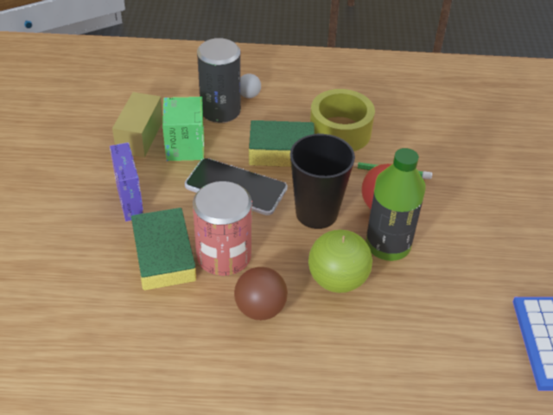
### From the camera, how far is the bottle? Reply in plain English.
The depth of the bottle is 95 cm.

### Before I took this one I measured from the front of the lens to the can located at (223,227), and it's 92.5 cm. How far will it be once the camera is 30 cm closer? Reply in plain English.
Going by the figure you gave, it's 62.5 cm.

